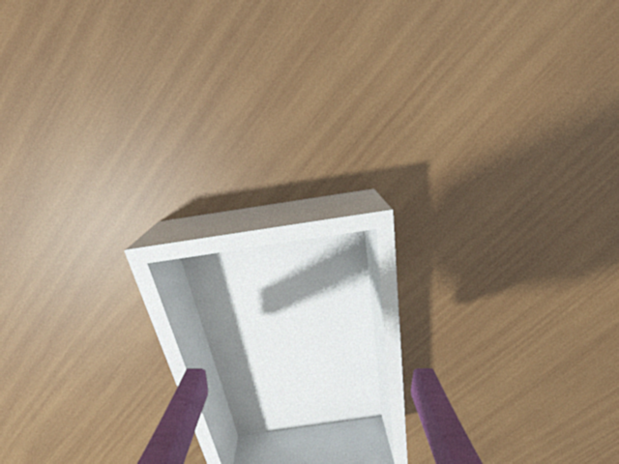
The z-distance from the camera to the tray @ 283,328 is 15.8 centimetres.
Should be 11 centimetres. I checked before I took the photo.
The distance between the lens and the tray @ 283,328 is 11 centimetres.
